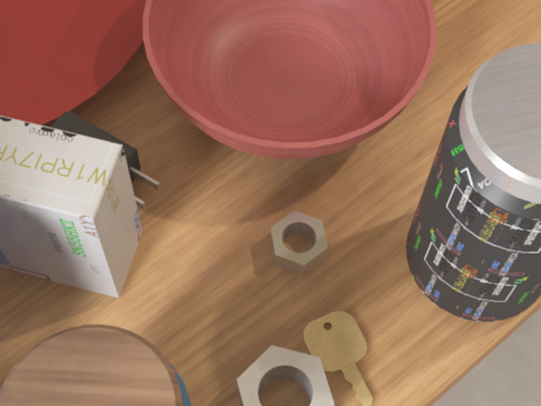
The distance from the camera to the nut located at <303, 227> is 18.1 inches.
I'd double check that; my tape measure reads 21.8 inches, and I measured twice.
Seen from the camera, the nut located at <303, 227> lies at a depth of 21.8 inches.
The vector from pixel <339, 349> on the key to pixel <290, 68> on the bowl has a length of 7.6 inches.
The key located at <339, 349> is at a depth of 20.7 inches.
